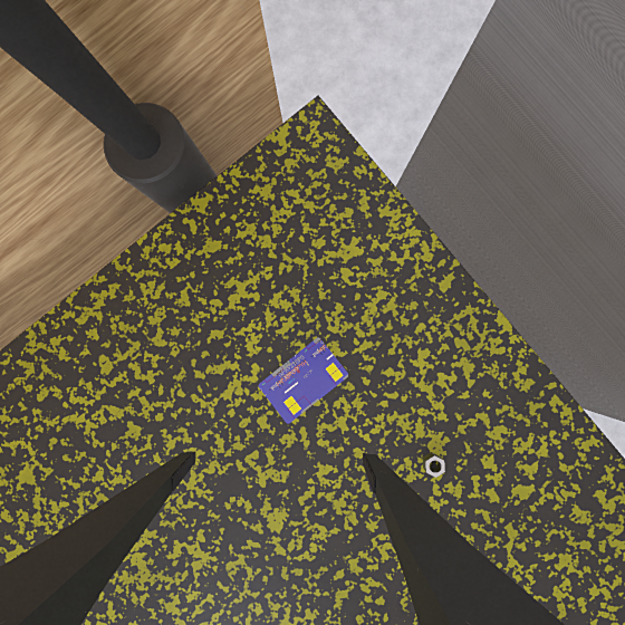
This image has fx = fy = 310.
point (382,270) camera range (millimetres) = 340
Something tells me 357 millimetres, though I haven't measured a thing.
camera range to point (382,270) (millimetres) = 340
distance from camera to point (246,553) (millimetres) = 332
